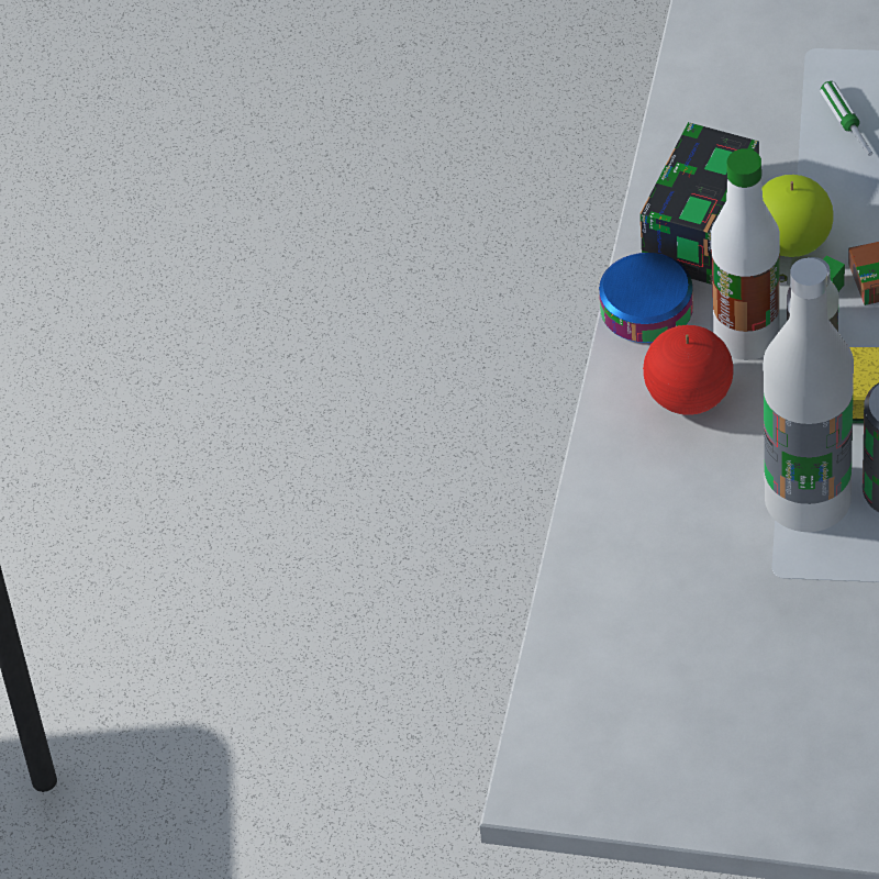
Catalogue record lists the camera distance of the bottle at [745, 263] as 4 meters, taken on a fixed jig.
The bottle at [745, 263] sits 4 meters from the camera.
